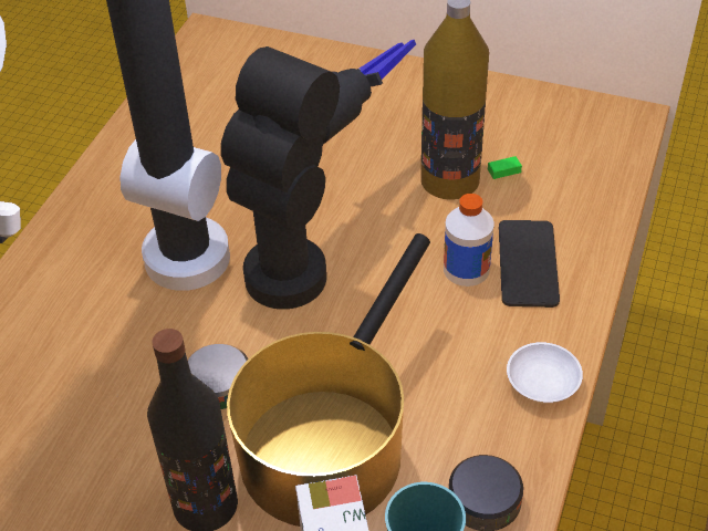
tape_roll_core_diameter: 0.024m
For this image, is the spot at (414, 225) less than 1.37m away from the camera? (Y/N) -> N
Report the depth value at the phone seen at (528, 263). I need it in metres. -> 1.55m
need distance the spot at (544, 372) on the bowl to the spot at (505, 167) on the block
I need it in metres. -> 0.37m
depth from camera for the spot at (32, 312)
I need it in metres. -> 1.53m
